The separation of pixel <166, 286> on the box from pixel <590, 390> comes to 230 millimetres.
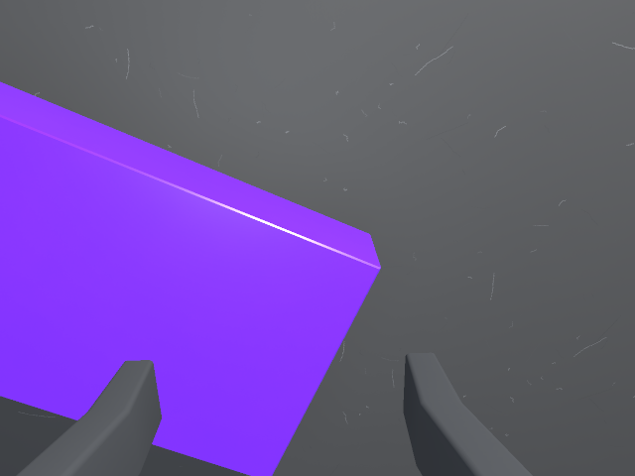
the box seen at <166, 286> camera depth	219 millimetres
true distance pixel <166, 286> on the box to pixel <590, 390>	230 millimetres
